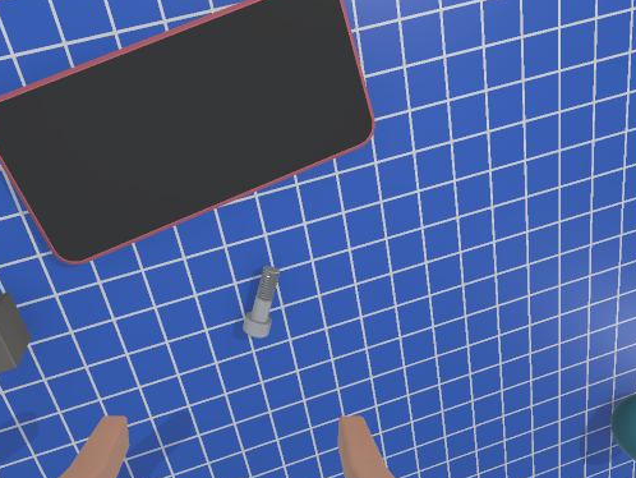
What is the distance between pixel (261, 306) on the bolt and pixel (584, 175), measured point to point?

17.6 cm

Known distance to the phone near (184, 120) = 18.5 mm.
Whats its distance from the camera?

It looks closer to 18.5 cm, so I'd double-check that 18.5 mm.

